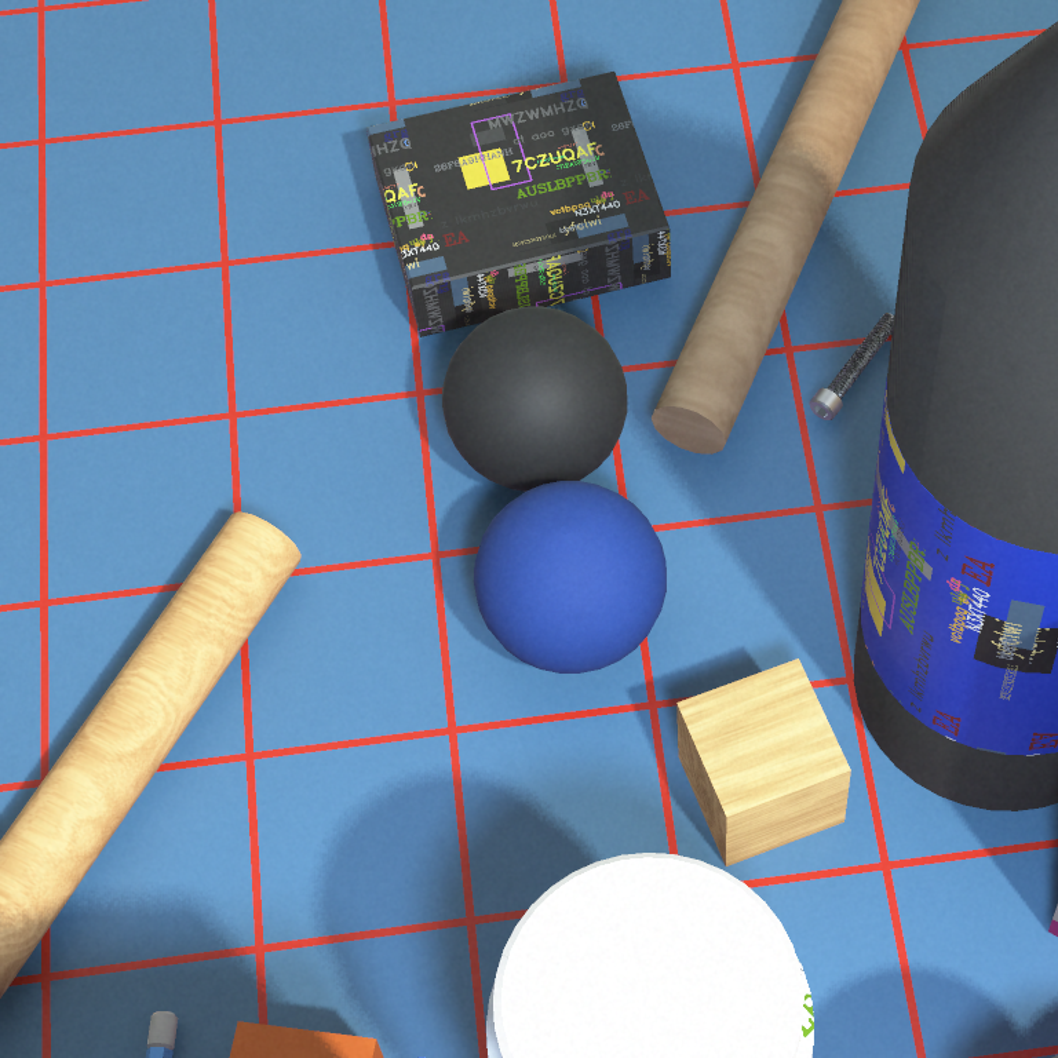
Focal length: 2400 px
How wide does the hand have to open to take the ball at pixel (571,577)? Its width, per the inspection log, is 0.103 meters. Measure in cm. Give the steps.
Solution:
True size = 10.3 cm (as stated)
No estimate is needed, so the answer is 10.3 cm.
